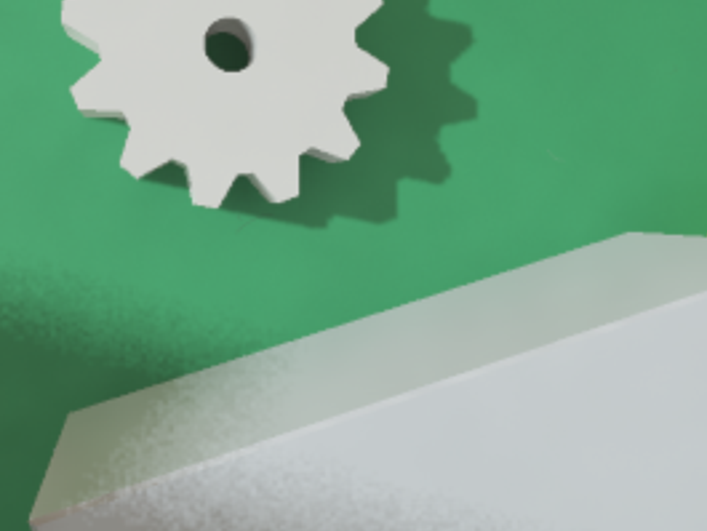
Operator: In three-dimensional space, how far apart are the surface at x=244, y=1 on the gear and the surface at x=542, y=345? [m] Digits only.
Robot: 0.082
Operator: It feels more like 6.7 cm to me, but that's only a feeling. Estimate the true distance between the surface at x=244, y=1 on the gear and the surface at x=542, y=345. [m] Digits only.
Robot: 0.082
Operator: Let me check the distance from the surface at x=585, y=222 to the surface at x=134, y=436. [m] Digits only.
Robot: 0.103
